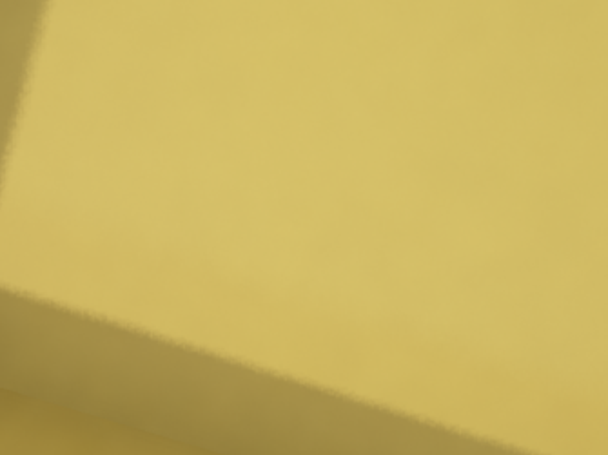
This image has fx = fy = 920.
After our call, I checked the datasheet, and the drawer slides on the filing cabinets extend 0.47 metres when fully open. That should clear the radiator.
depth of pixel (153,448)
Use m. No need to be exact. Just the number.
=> 0.28
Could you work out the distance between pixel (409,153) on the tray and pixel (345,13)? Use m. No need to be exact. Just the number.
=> 0.04
